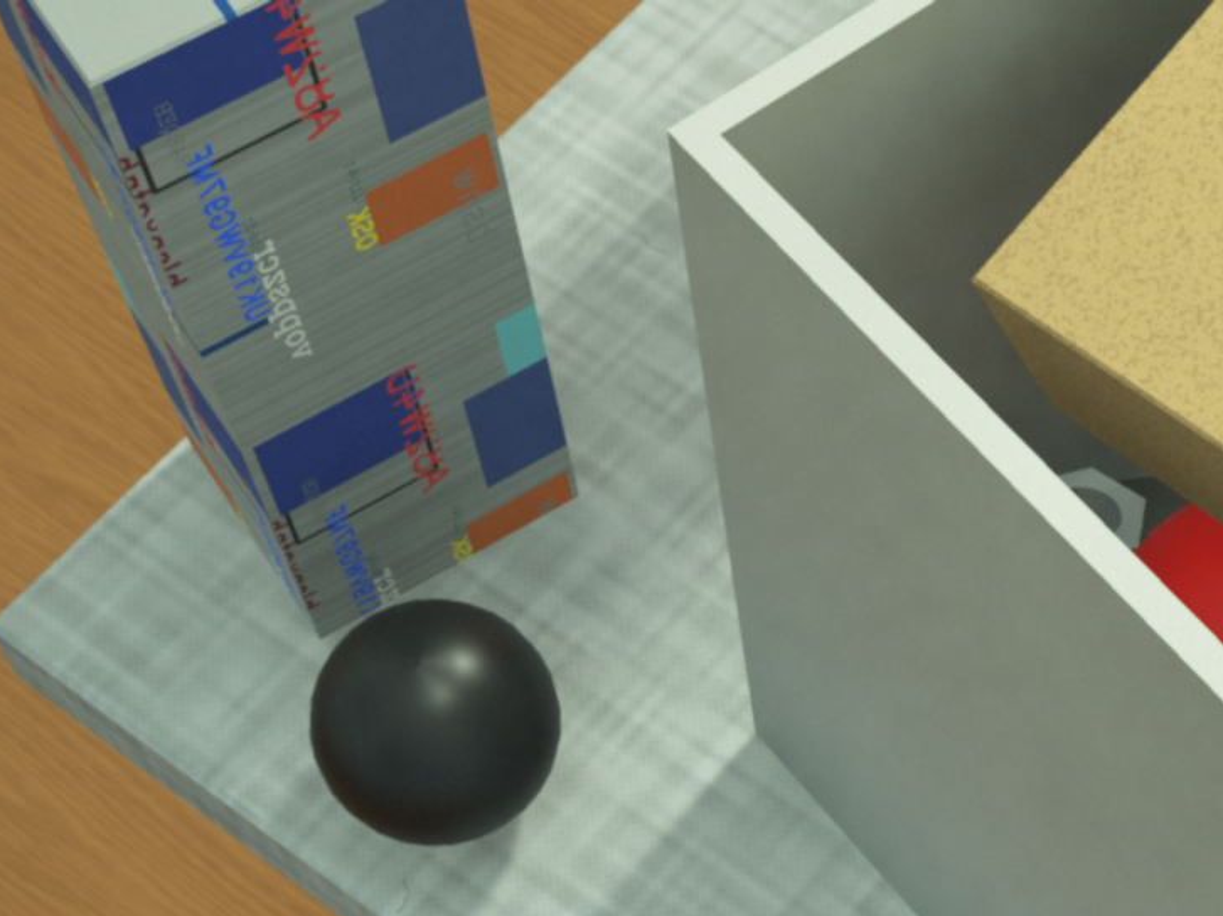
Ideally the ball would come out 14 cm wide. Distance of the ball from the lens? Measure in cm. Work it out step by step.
Actual span ≈ 5.5 cm
Endpoints: (347, 634), (523, 811)
Span in pixels = √((523 - 347)² + (811 - 634)²) = 250 px
Focal length ≈ 2770 px
Distance = focal length × actual span / span in pixels = 2770 × 5.5 / 250 = 60.9 cm
